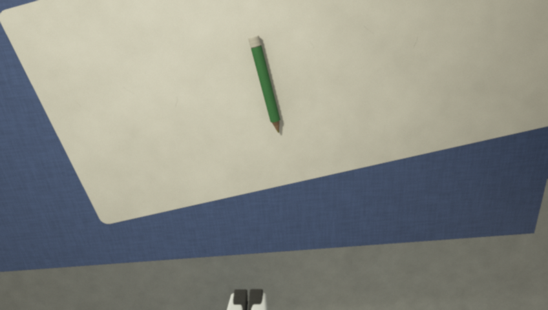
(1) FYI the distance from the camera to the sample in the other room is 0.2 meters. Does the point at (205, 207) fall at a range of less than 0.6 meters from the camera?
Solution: Yes.
